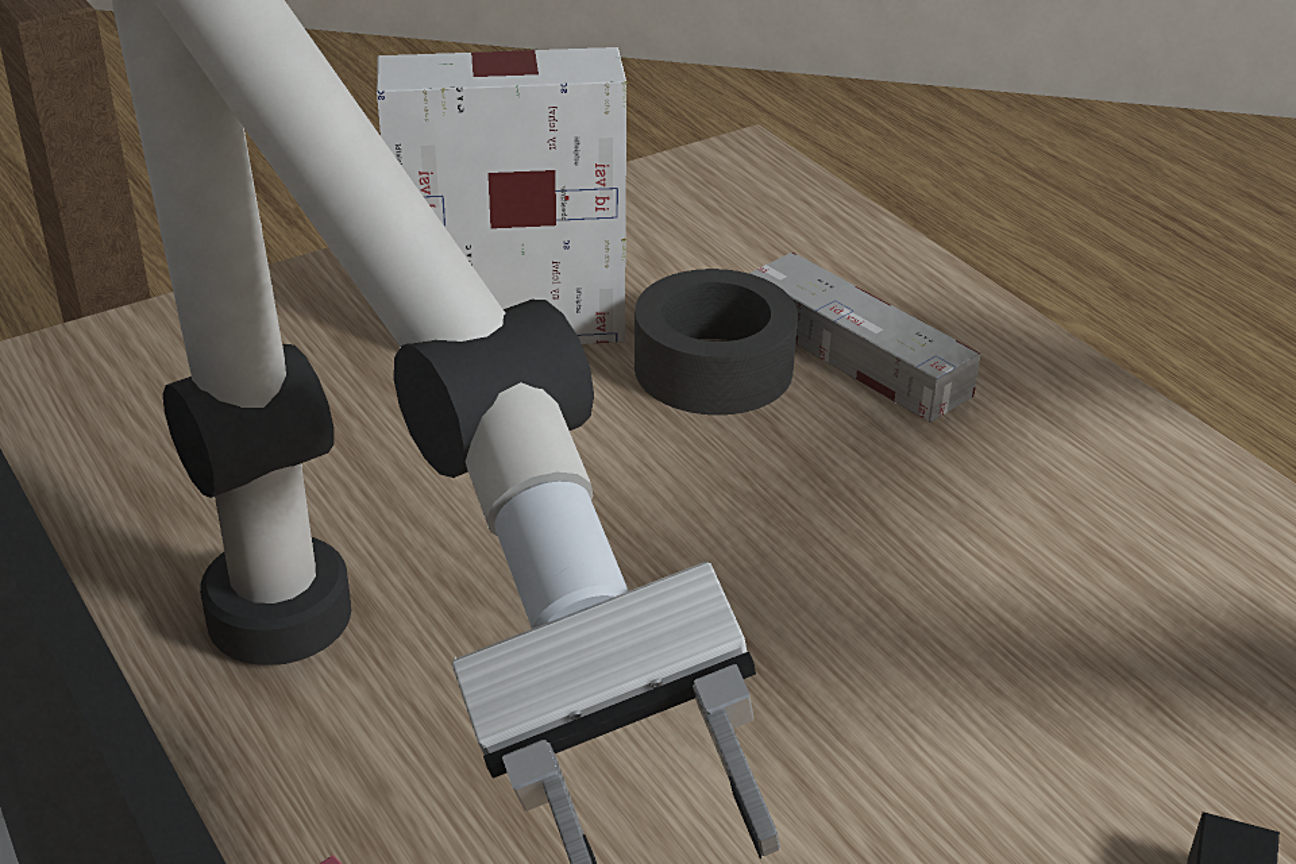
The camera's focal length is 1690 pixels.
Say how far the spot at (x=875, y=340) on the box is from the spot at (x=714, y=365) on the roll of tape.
118 millimeters
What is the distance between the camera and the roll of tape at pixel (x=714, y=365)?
1127 millimeters
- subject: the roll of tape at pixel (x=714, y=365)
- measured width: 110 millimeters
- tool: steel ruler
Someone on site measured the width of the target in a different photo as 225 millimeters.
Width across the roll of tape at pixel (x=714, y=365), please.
110 millimeters
